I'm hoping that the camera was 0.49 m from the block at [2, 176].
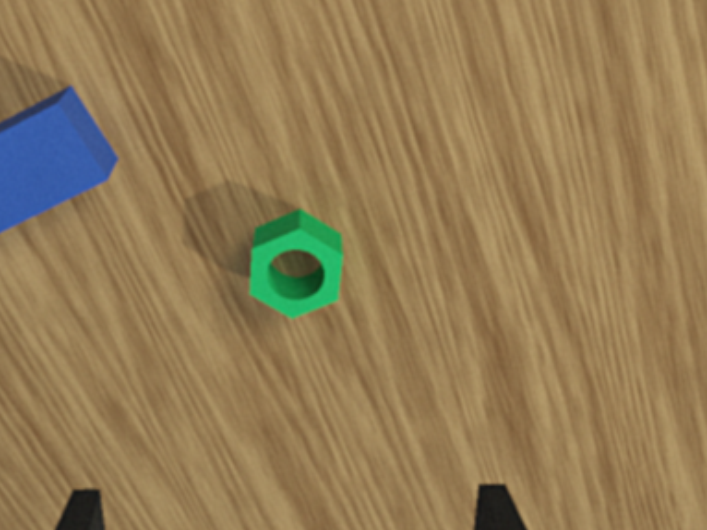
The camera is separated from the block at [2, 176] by 0.24 m.
